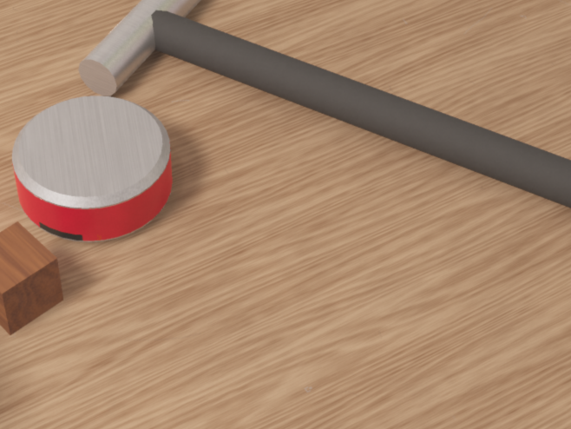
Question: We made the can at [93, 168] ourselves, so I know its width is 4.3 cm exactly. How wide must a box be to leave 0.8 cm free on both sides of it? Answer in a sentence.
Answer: That comes to 5.9 cm.

